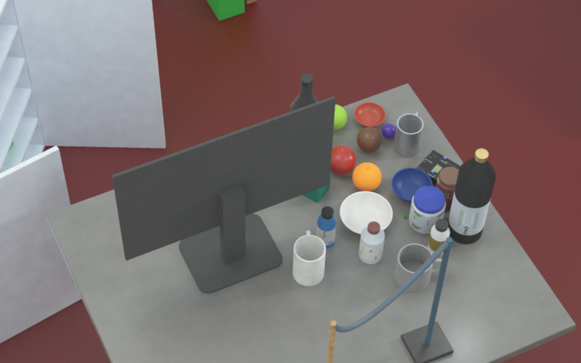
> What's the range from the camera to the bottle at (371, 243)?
Approximately 306 cm.
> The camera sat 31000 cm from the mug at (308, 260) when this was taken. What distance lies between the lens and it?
That 31000 cm doesn't fit this picture. I'd estimate 313 cm.
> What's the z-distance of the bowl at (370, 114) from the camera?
Close to 340 cm.
